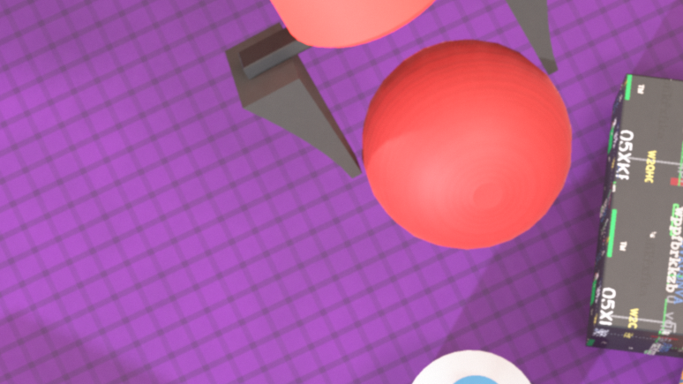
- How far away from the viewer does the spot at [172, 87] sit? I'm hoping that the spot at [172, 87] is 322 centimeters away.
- About 176 centimeters
